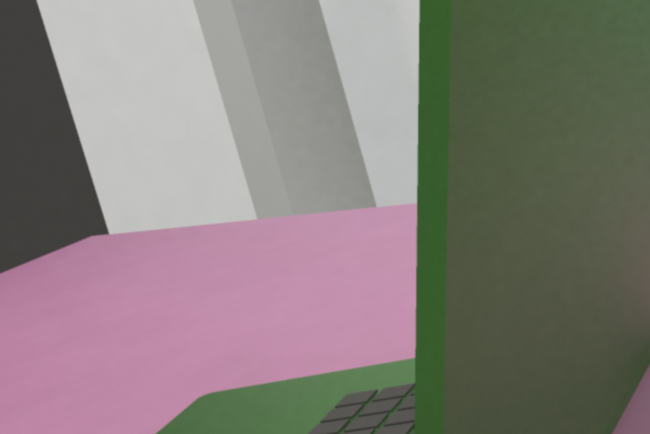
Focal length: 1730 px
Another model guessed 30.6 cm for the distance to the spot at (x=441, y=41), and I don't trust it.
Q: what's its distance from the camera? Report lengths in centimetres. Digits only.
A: 42.2
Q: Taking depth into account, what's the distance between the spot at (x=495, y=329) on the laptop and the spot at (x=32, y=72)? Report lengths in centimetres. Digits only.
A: 141.5
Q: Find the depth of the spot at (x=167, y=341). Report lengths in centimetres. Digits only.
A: 109.7
